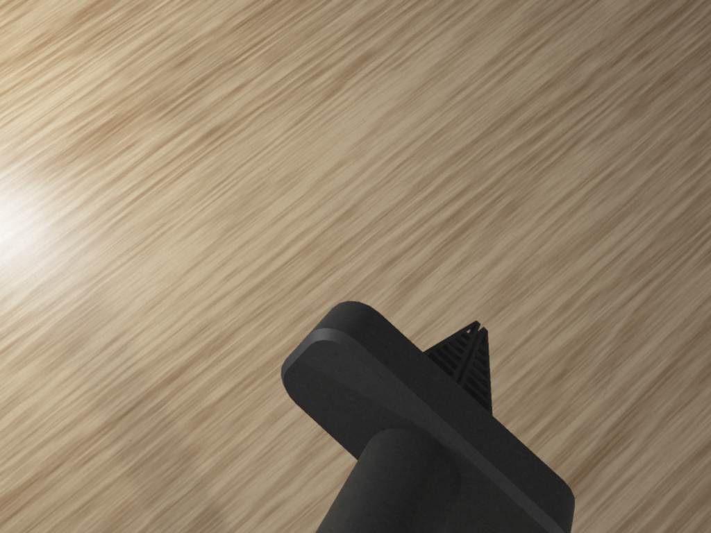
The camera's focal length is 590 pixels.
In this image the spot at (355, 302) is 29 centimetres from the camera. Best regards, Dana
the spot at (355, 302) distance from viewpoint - 29 centimetres
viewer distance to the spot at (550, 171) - 62.7 centimetres
